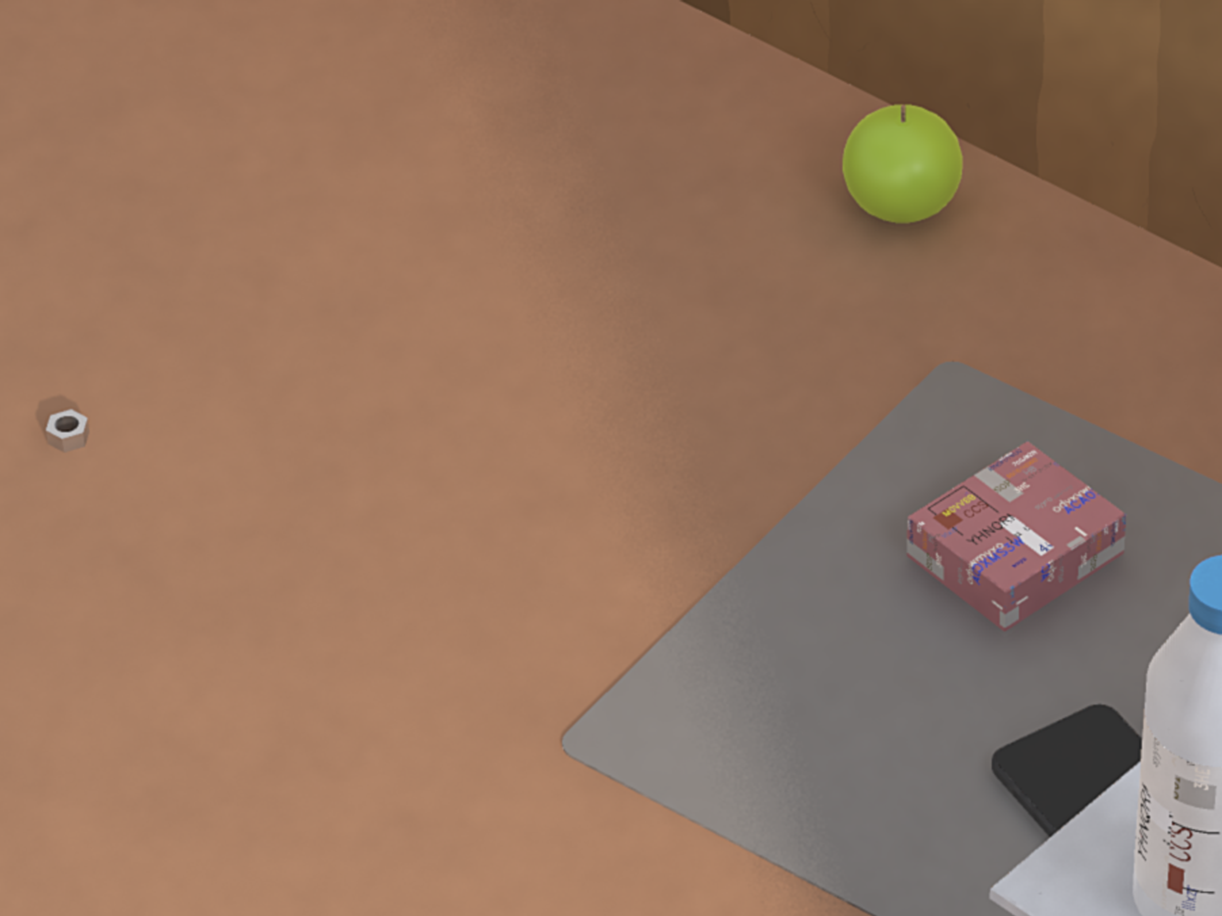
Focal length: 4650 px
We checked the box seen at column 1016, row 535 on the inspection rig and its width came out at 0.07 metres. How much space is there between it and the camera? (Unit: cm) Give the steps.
Real span ≈ 7.0 cm, as given
Edge pixels: (942, 583), (1088, 487)
Apparent span = √((1088 − 942)² + (583 − 487)²) = 175 px
Depth = focal length × real span / apparent span = 4650 × 7.0 / 175 = 186.0 cm
